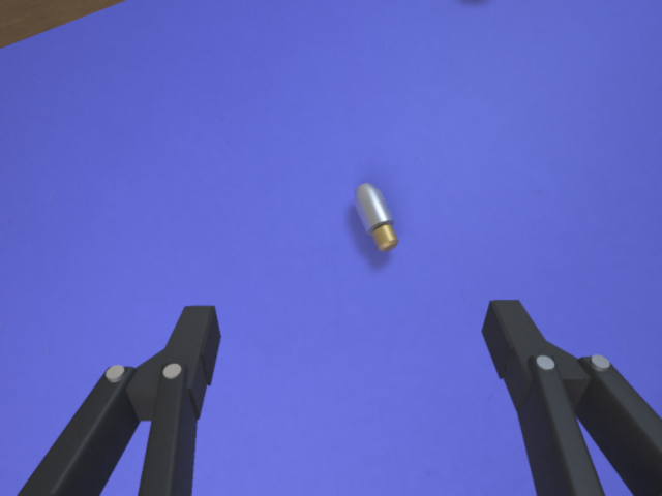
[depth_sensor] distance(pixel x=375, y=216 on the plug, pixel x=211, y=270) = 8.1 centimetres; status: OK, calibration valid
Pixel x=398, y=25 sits 27.6 centimetres from the camera.
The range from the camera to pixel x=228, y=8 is 28.2 centimetres.
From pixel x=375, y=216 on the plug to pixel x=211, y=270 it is 8.1 centimetres.
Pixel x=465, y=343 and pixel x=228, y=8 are 23.5 centimetres apart.
